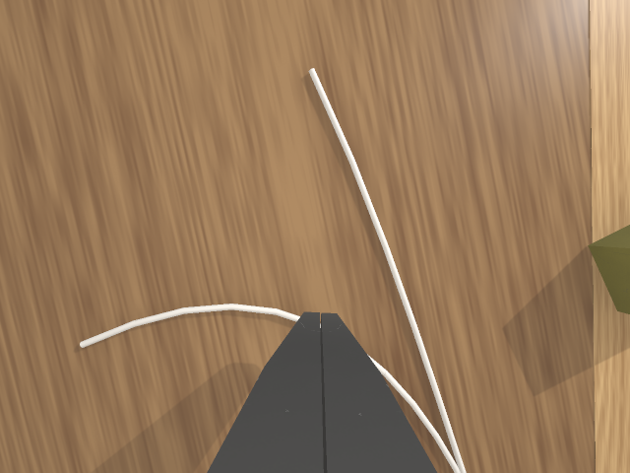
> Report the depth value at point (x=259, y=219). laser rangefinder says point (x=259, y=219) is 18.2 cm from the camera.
18.2 cm
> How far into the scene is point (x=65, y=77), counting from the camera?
17.6 cm
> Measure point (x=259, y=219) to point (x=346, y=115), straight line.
7.7 cm
